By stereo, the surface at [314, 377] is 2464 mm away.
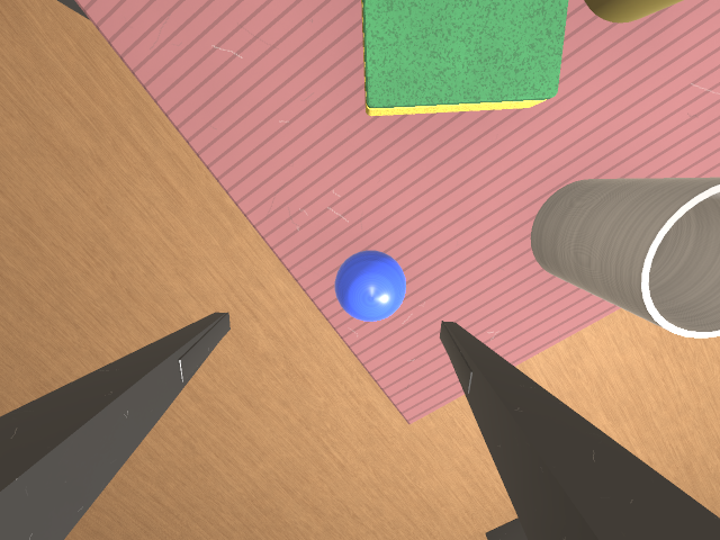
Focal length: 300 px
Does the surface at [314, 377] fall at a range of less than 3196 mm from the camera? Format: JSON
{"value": true}

